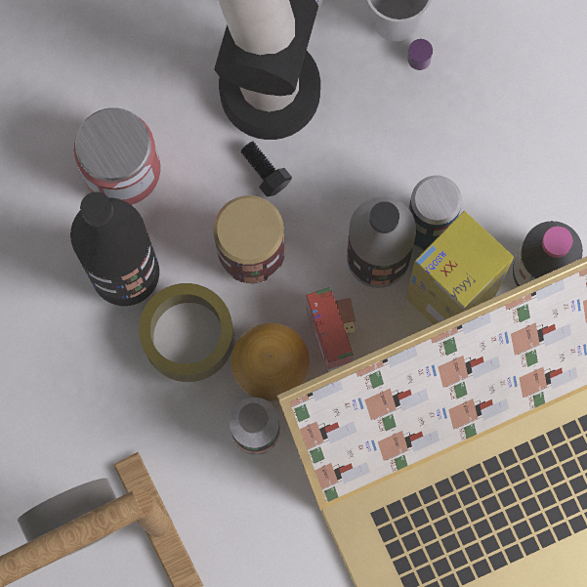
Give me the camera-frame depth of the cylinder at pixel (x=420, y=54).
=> The cylinder at pixel (x=420, y=54) sits about 2.2 metres away.
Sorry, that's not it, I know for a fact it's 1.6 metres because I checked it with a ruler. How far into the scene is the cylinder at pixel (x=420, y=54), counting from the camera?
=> The stated value is 1.6 metres.
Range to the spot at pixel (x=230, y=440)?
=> That's 1.6 metres.
